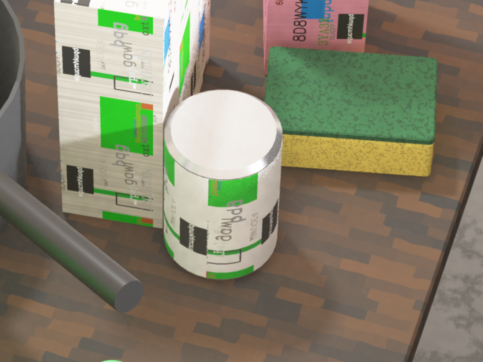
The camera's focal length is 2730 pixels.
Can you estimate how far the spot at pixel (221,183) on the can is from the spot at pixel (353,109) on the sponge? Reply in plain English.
Somewhere around 0.16 m.
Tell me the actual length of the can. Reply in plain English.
Somewhere around 0.13 m.
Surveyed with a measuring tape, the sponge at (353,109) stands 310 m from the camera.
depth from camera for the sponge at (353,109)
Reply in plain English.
About 1.81 m, going by the photo. Is 310 m a typo?
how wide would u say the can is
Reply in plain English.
About 0.07 m across.
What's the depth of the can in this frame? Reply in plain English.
I'd say 1.69 m.
